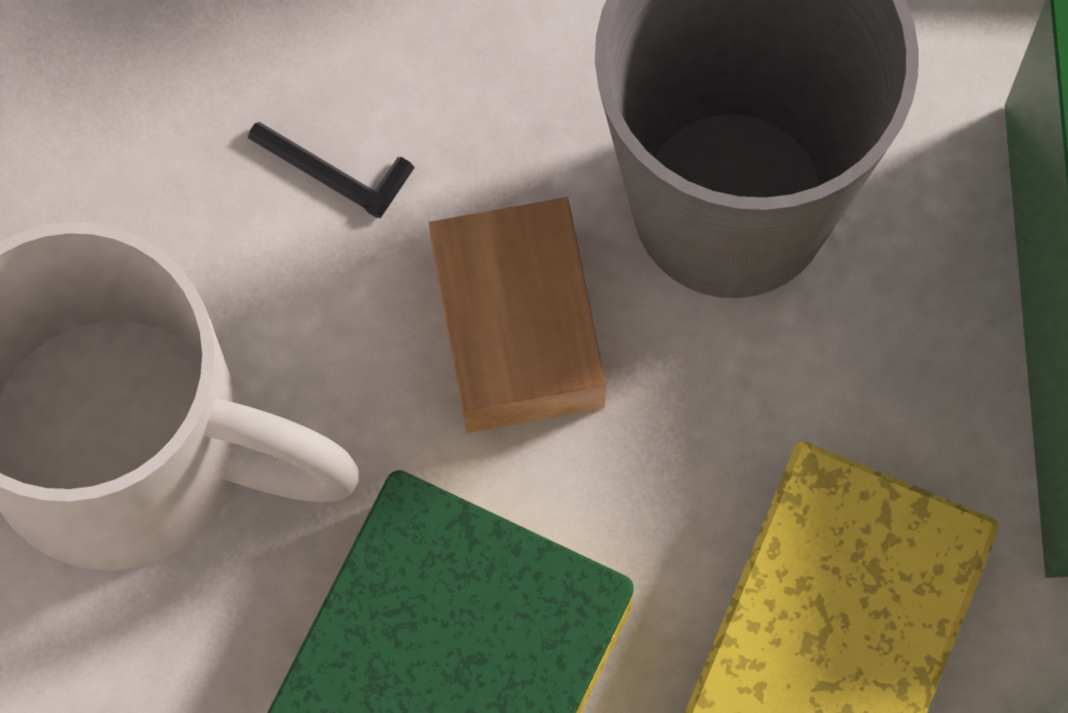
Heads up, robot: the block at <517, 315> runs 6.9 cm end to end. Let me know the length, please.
6.9 cm
